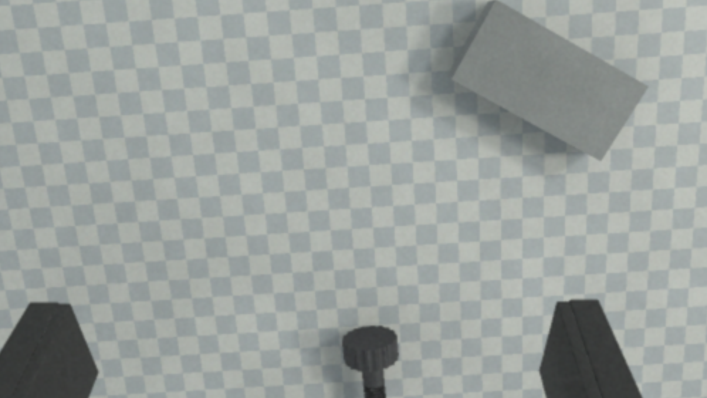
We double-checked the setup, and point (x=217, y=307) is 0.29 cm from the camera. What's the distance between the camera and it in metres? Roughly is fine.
About 0.29 m, going by the photo. Is 0.29 cm a typo?
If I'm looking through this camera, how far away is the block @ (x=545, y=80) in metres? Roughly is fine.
0.25 m.
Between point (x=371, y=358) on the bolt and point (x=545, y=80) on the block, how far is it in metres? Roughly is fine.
0.13 m.
